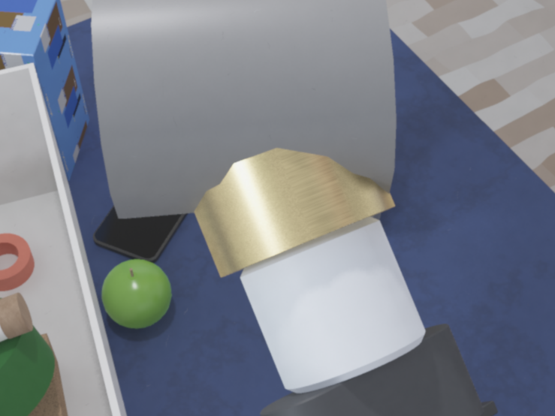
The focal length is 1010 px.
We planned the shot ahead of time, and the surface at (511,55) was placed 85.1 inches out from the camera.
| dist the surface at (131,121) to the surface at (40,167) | 24.7 inches |
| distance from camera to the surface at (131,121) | 14.7 inches |
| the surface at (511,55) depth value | 85.1 inches |
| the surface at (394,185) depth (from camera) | 39.7 inches |
